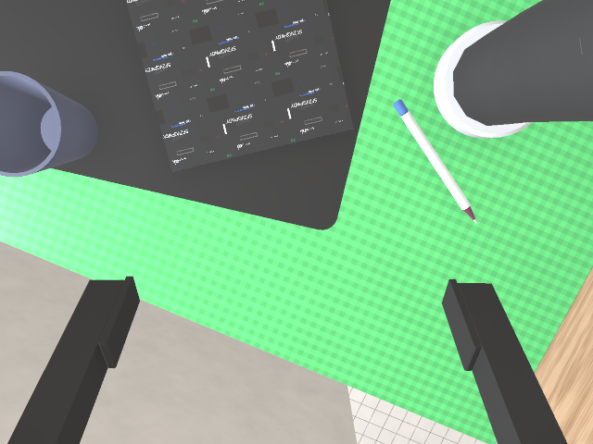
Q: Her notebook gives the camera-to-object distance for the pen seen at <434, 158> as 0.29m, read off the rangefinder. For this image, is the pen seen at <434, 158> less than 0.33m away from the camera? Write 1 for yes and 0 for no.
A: 1
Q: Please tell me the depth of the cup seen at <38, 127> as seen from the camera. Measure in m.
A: 0.29m
